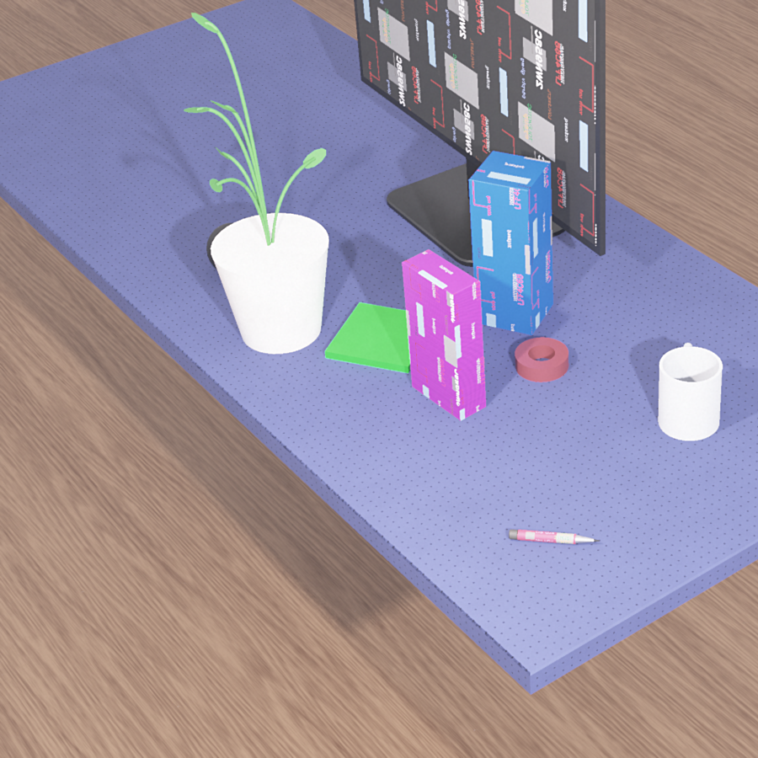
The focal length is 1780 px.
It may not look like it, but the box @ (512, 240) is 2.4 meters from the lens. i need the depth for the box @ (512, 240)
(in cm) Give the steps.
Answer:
Depth = 240.0 cm (as stated)
No estimate is needed, so the answer is 240.0 cm.
